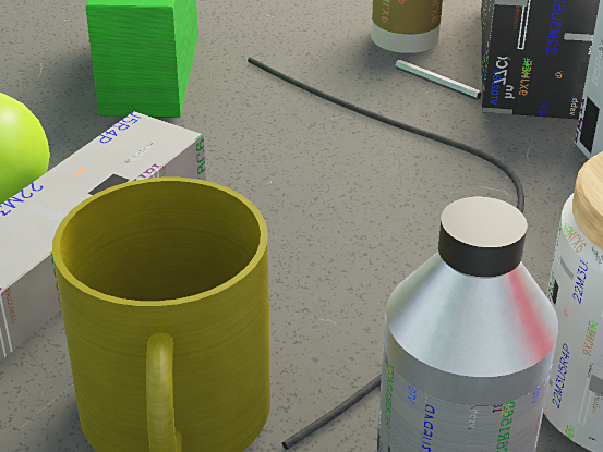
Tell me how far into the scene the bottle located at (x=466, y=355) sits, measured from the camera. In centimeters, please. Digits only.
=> 38.3
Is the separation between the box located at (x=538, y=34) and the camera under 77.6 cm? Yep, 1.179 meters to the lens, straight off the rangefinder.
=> no
